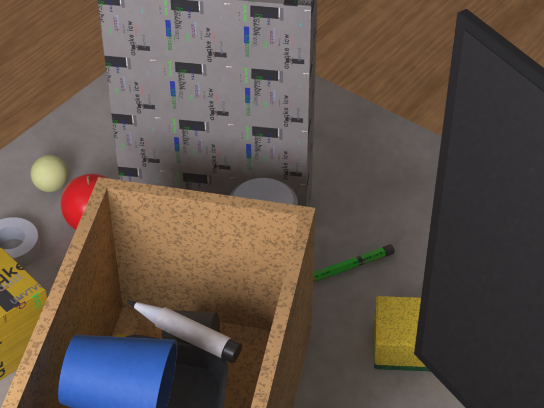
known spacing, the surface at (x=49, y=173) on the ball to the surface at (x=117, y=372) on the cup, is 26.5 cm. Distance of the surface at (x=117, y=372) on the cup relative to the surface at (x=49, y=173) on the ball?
26.5 cm
